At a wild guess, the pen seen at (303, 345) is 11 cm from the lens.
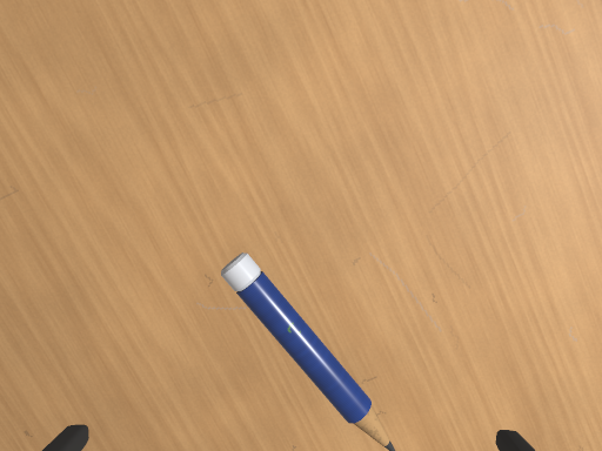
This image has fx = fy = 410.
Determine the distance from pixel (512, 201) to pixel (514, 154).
1.5 cm
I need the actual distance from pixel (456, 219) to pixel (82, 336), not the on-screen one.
13 cm
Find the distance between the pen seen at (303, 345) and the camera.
12.7 cm
